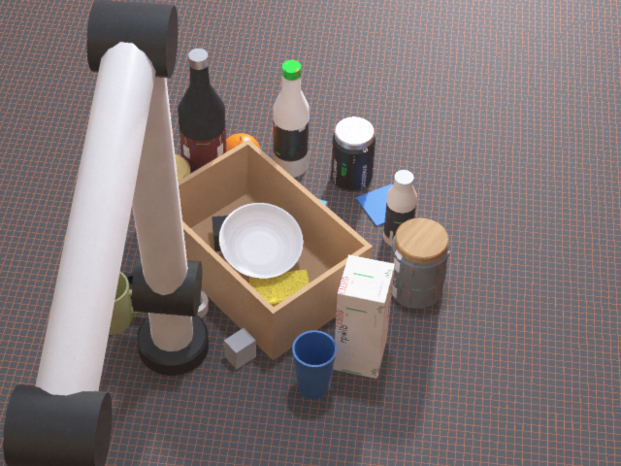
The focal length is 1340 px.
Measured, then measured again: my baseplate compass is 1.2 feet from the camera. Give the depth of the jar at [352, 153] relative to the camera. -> about 7.3 feet
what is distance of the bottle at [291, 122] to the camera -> about 7.3 feet
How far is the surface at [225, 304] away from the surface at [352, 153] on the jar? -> about 1.1 feet
